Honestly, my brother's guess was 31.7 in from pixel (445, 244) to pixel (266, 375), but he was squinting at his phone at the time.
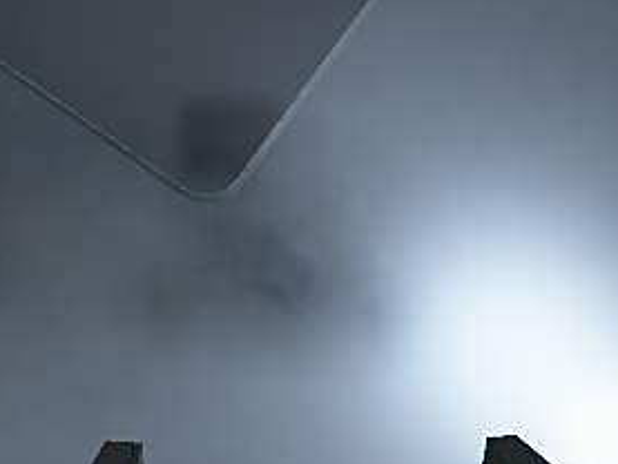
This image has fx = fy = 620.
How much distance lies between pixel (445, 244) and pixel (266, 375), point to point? About 2.3 in
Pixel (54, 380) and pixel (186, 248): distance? About 2 in
